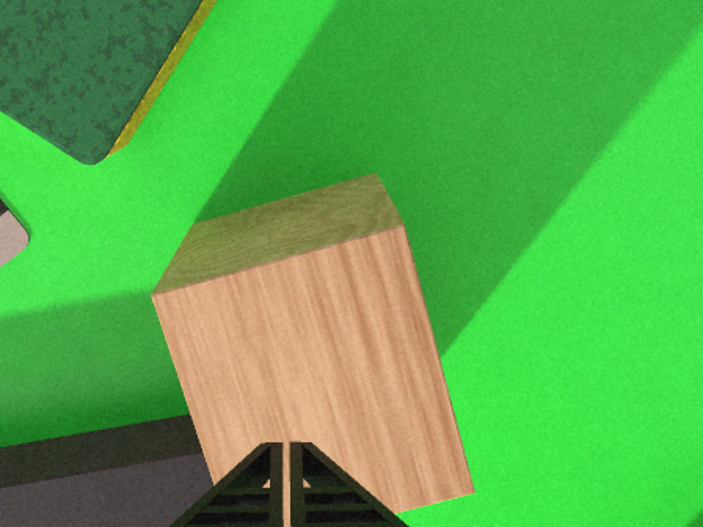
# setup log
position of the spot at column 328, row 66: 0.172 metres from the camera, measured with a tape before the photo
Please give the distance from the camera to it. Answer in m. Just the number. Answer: 0.172
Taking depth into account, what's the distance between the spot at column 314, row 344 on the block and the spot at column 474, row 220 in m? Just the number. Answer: 0.059
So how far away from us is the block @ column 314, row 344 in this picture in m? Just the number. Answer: 0.13
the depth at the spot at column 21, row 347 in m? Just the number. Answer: 0.18
